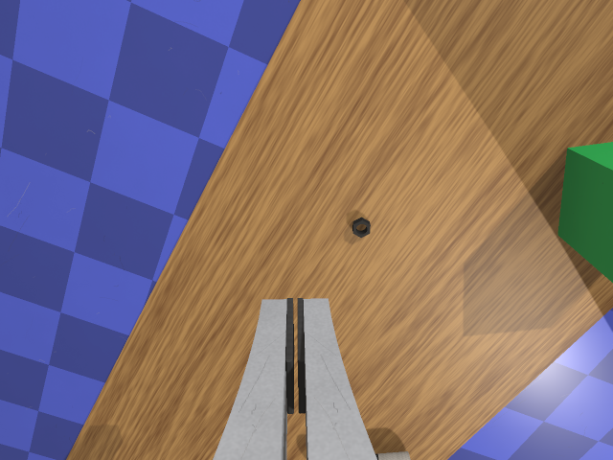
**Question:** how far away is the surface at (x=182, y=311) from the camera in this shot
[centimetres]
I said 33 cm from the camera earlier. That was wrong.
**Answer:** 28

